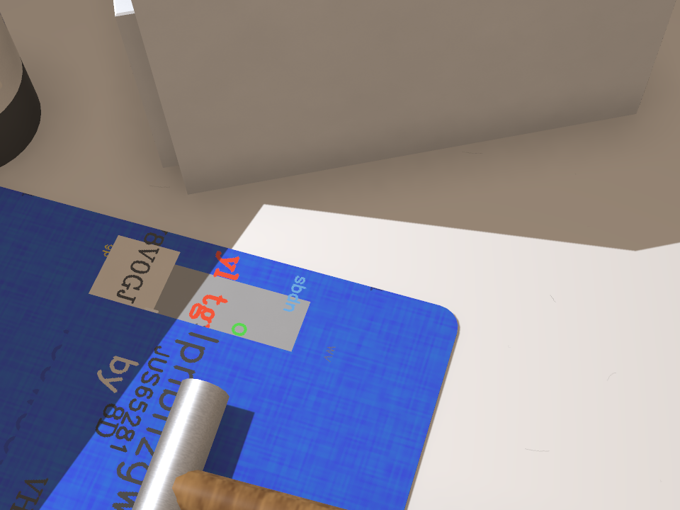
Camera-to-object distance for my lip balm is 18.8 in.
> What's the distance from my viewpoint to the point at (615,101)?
Around 24.7 in
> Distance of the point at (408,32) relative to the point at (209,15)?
Around 4.2 in
